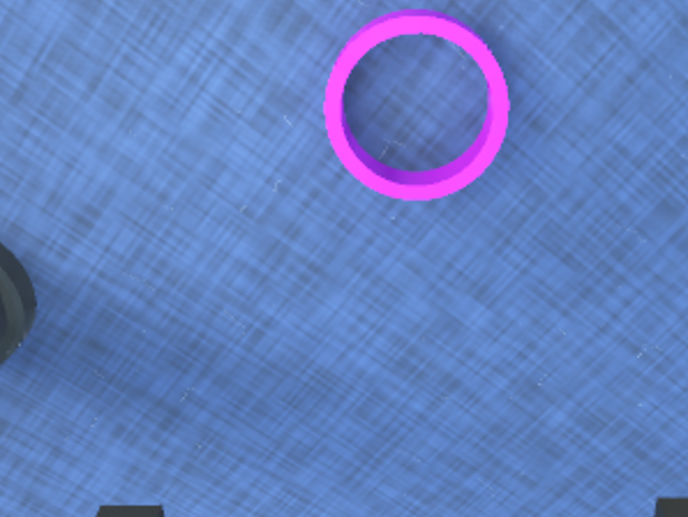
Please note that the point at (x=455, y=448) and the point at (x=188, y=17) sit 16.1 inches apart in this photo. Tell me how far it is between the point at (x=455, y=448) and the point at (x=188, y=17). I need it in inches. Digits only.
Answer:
16.1
